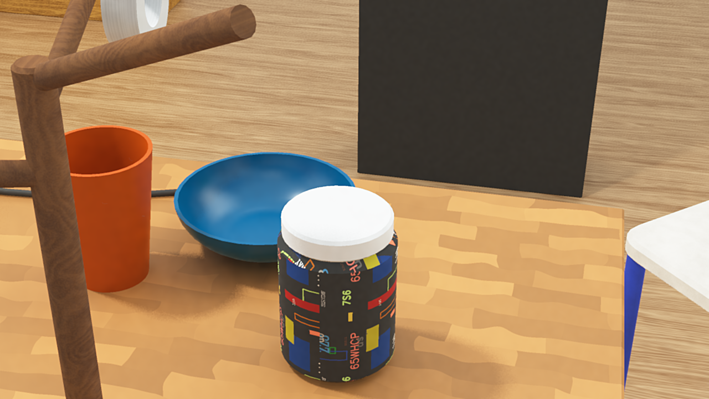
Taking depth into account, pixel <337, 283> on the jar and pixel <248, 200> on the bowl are 24.7cm apart.
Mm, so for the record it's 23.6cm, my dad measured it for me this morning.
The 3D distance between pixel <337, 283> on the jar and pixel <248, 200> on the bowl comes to 23.6cm.
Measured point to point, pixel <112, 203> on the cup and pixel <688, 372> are 140.2cm apart.
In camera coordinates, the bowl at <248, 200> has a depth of 84.6cm.
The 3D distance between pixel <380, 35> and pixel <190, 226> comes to 157.2cm.
